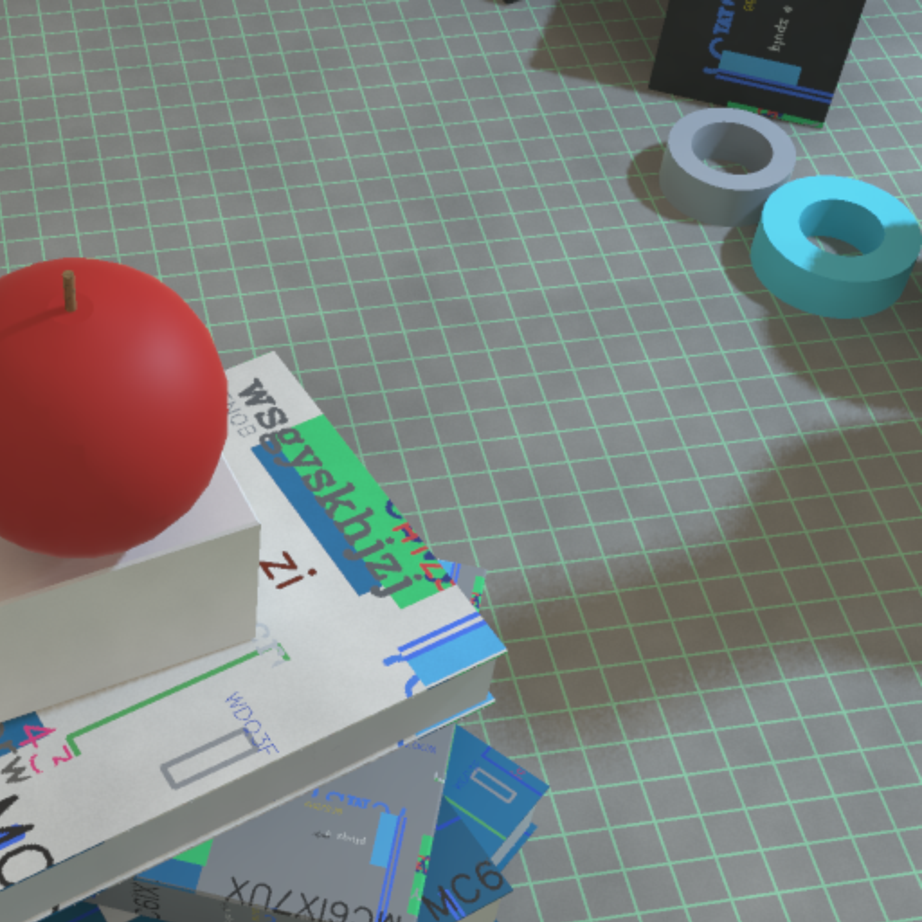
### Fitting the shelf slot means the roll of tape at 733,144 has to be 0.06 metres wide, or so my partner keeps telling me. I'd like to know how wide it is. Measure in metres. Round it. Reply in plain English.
The width of the roll of tape at 733,144 is 0.05 metres.

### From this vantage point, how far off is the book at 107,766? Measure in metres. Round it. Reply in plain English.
In camera coordinates, the book at 107,766 has a depth of 0.46 metres.

